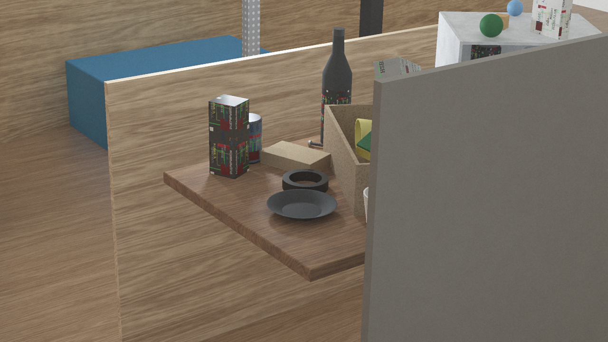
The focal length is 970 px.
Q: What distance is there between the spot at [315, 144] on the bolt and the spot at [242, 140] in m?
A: ~0.27 m.
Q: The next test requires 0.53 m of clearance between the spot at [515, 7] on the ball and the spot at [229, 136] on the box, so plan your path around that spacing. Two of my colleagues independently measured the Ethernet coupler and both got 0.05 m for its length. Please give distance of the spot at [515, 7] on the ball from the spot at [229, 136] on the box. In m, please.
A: ~0.85 m.
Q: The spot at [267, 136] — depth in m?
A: ~2.8 m.
